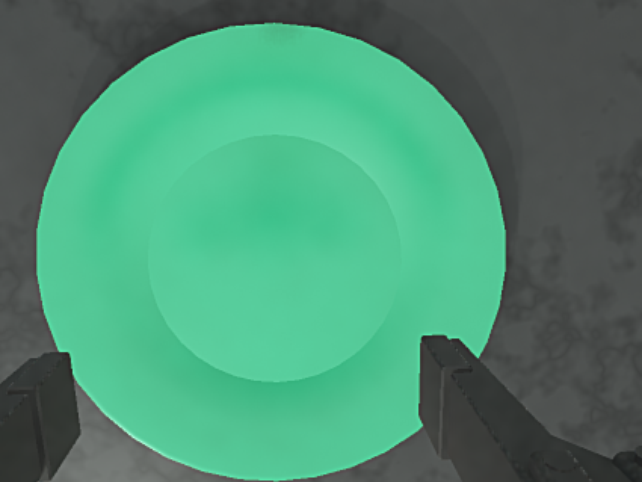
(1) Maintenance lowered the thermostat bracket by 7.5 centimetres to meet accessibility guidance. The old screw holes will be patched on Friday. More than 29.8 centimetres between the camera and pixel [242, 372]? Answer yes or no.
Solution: No
